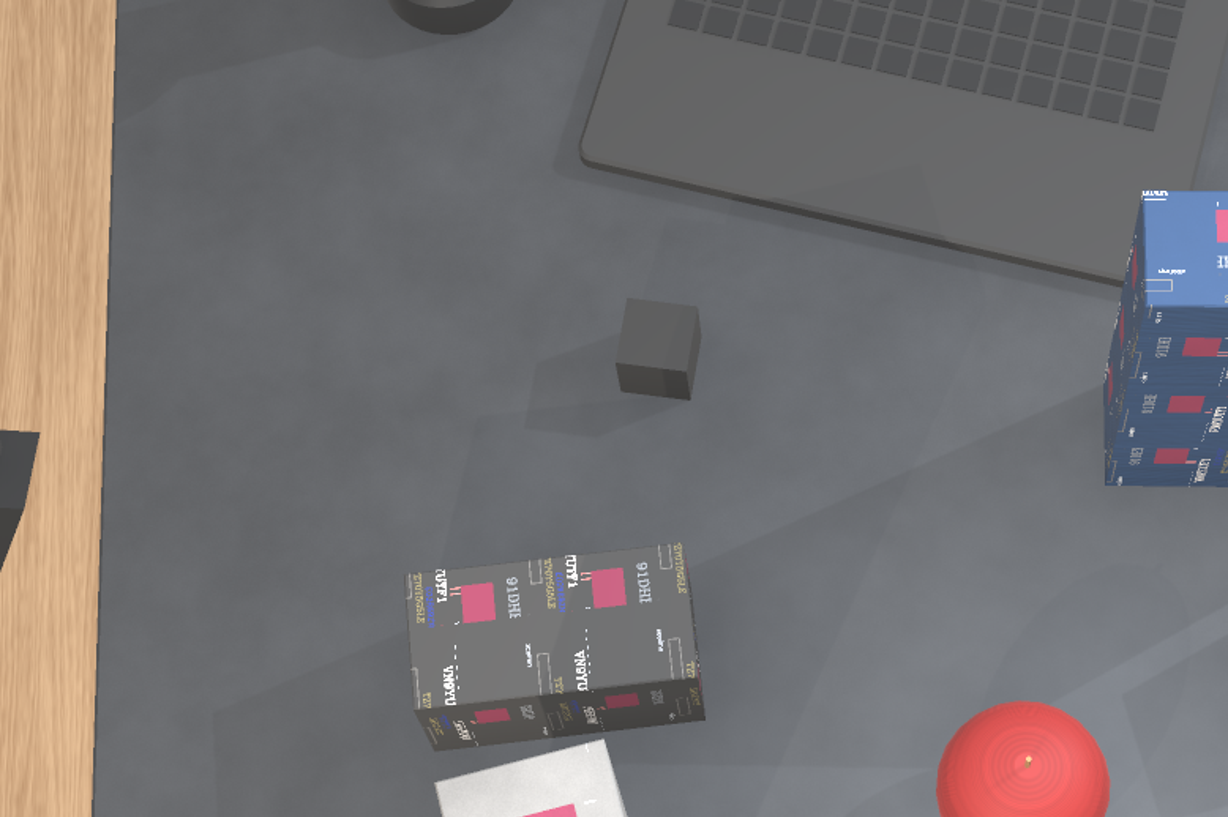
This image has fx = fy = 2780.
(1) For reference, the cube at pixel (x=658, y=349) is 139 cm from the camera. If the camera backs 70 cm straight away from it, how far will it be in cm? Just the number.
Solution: 209
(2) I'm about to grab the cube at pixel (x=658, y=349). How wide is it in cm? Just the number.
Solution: 4
